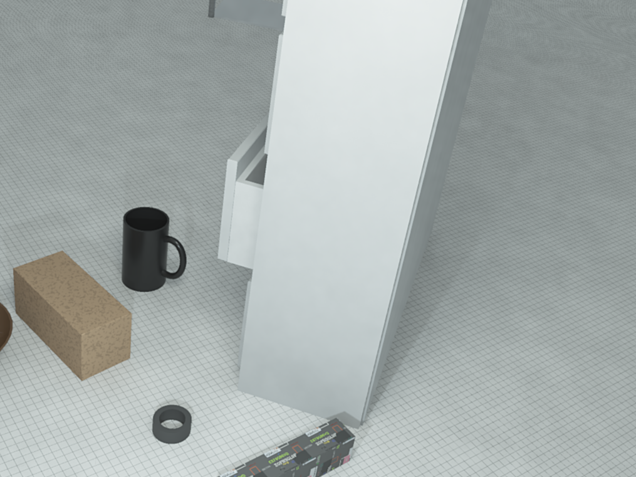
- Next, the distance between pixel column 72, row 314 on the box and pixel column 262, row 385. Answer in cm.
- about 25.6 cm
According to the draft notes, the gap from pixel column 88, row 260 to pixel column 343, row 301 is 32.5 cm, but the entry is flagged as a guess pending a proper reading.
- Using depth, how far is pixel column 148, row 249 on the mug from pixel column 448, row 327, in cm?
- about 45.9 cm
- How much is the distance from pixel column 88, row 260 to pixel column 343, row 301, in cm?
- about 48.7 cm
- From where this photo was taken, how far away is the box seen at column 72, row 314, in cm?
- about 111.6 cm
